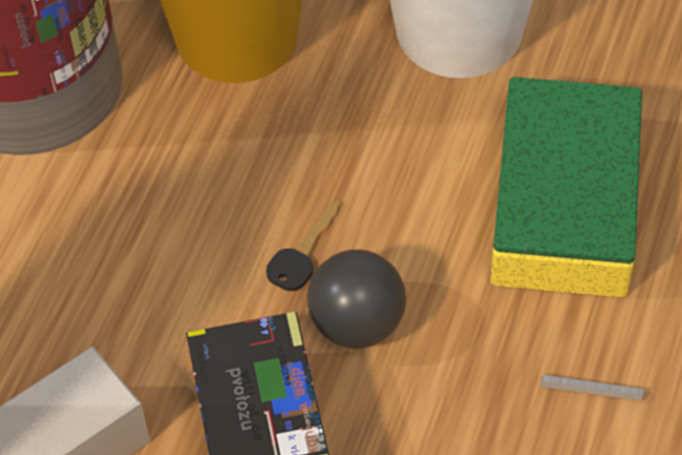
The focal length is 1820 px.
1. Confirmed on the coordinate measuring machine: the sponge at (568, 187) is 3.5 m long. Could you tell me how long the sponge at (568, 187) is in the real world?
Roughly 0.099 m. The 3.5 m figure must have the wrong number or unit.
